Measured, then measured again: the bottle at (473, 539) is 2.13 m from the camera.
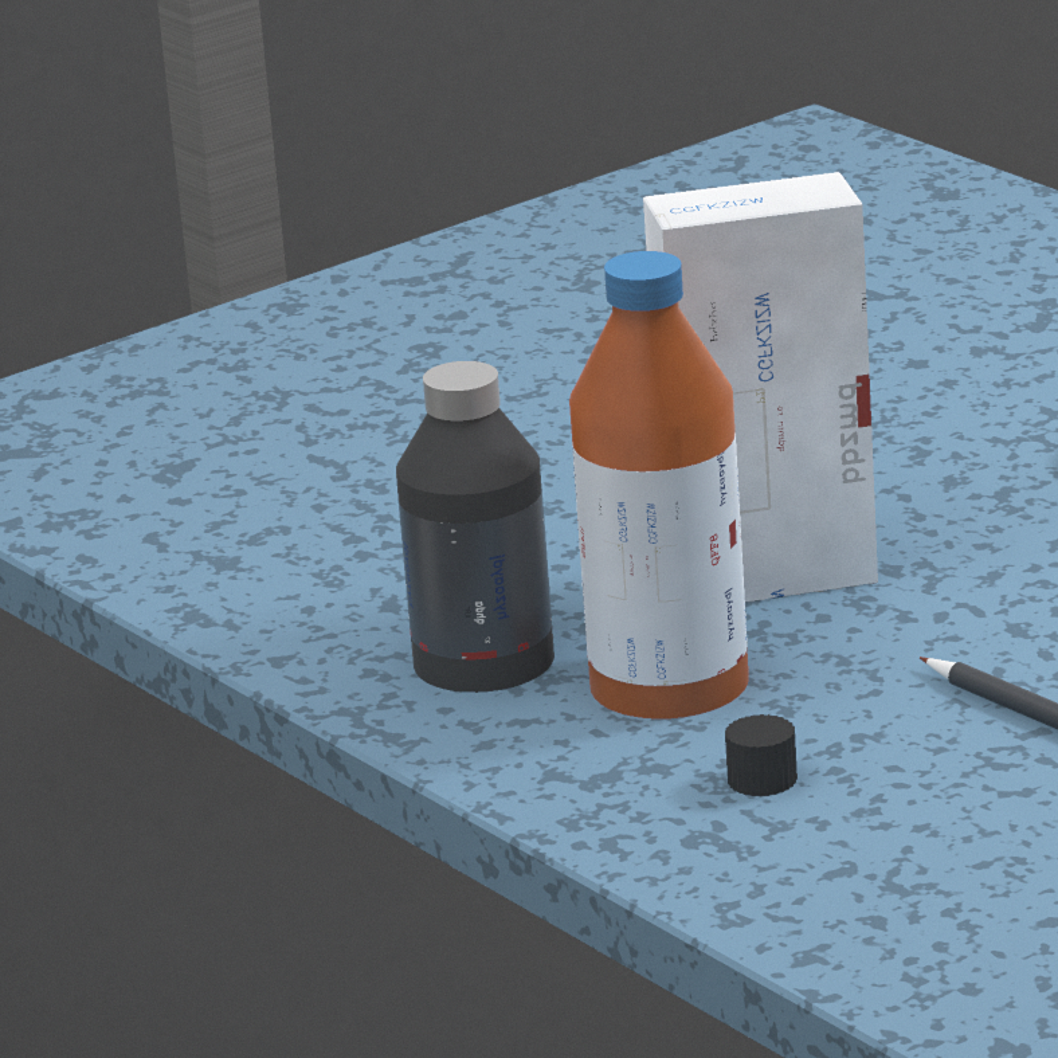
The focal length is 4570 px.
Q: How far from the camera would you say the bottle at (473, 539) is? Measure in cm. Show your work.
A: Distance from the camera = 213.0 cm (your figure)
So the depth is 213.0 cm.
